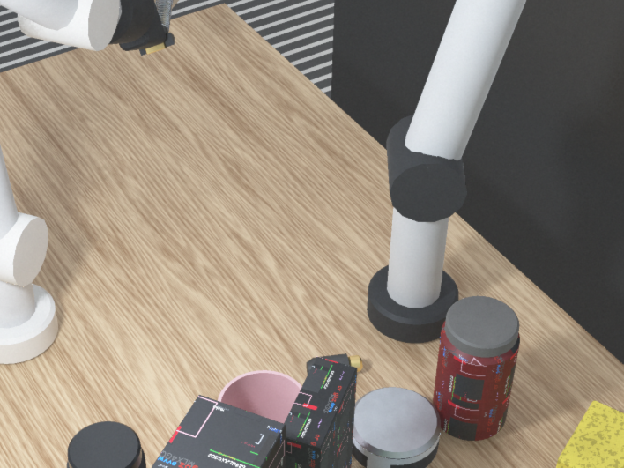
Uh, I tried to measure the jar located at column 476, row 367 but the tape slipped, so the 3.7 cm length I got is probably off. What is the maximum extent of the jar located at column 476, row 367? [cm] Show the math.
Distance ≈ 116.2 cm
Endpoints: (467, 440), (485, 296)
Apparent size = √((485 − 467)² + (440 − 296)²) = 145 px
Focal length ≈ 1260 px
True size = distance × apparent size / focal length = 116.2 × 145 / 1260 = 13.4 cm
